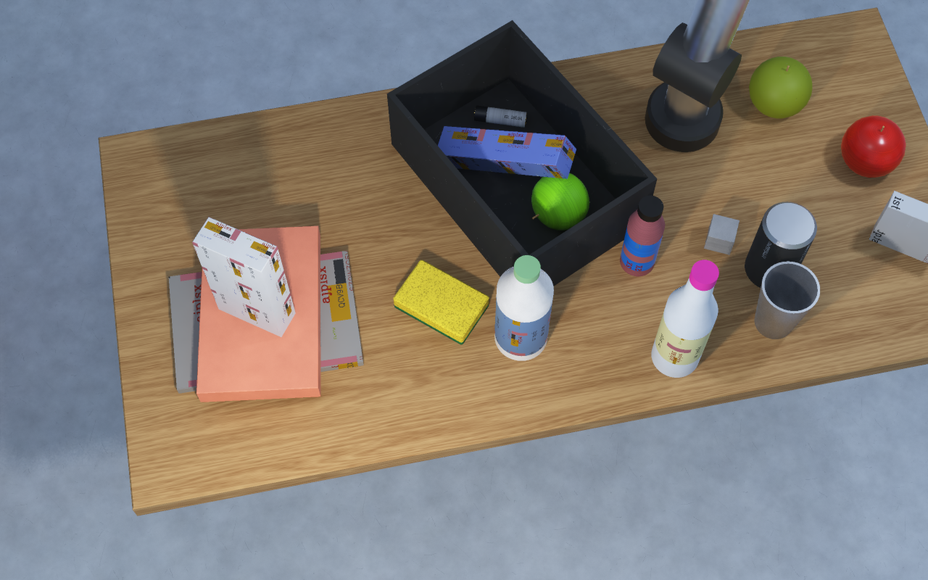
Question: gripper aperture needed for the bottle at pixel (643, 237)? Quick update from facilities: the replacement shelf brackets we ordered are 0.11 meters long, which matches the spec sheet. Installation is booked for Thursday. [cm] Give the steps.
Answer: Depth ≈ 161.0 cm
Endpoints: (625, 231), (661, 240)
Size in the image = √((661 − 625)² + (240 − 231)²) = 37 px
Focal length ≈ 1310 px
Physical size = depth × size in the image / focal length = 161.0 × 37 / 1310 = 4.5 cm
